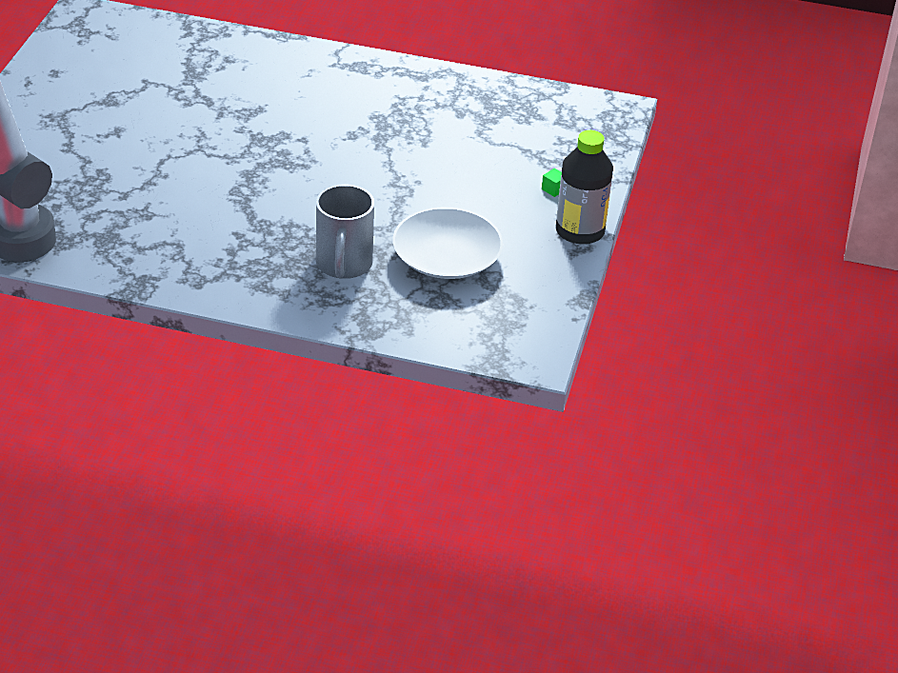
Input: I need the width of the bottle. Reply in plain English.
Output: My estimate is 0.06 meters.
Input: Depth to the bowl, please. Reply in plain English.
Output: It's 2.25 meters away.
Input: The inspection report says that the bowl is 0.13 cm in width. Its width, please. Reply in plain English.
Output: 0.13 cm can't be right. It looks like about 0.13 meters.
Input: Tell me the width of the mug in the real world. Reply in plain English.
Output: The mug: about 0.06 meters.
